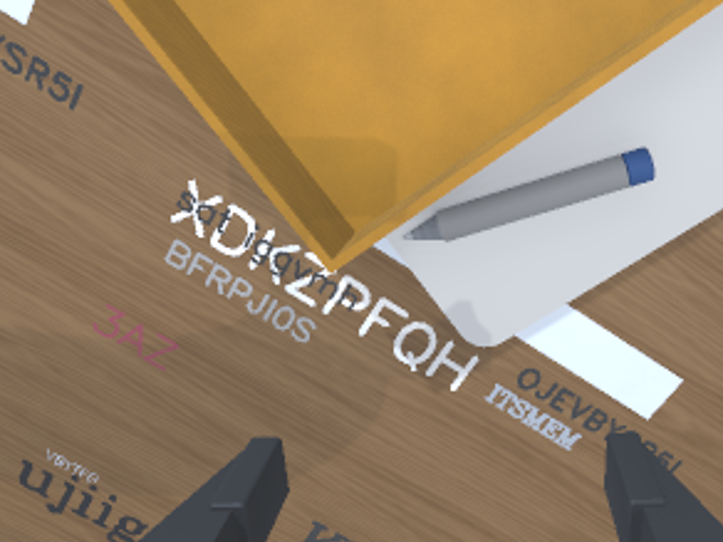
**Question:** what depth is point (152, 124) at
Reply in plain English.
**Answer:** The z-distance from the camera to point (152, 124) is 10.9 inches.

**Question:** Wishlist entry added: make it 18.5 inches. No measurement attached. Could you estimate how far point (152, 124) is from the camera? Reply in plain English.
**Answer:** The z-distance from the camera to point (152, 124) is 10.9 inches.

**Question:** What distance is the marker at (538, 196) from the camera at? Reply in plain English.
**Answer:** Relative to the camera, the marker at (538, 196) sits at a depth of 9.1 inches.

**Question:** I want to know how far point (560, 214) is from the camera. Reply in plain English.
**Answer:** The distance between the lens and point (560, 214) is 9.6 inches.

